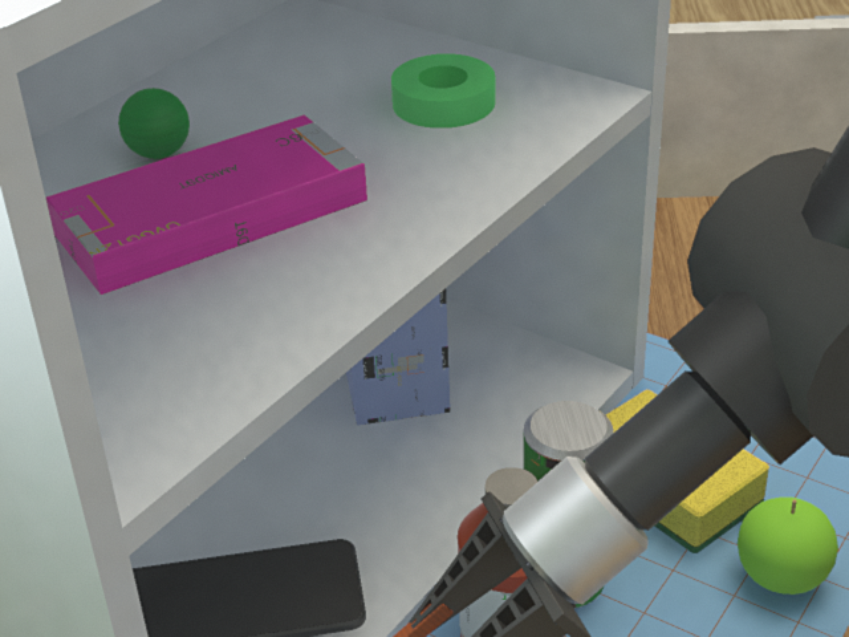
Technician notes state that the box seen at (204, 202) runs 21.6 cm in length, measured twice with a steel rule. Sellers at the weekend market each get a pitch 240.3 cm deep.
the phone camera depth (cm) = 111.2
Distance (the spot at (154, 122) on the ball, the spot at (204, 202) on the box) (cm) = 11.8
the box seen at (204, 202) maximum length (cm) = 21.6
